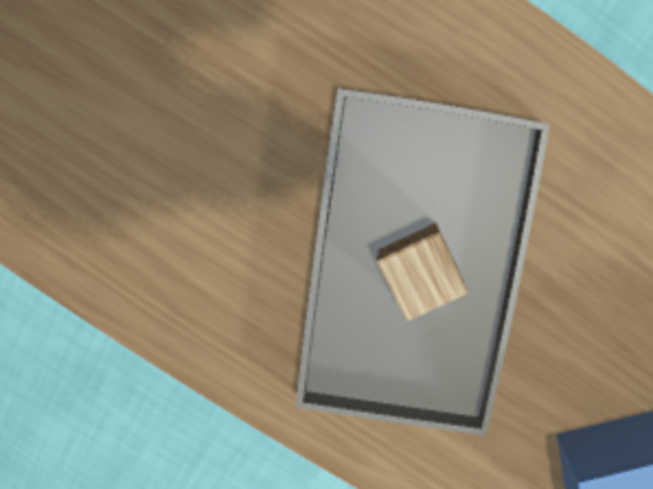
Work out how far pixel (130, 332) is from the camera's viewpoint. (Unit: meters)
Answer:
0.376m.
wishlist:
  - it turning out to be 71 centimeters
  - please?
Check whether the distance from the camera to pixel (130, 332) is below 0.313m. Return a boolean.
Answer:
False
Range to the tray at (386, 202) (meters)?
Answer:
0.347m.
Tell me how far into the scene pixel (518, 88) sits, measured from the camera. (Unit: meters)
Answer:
0.333m.
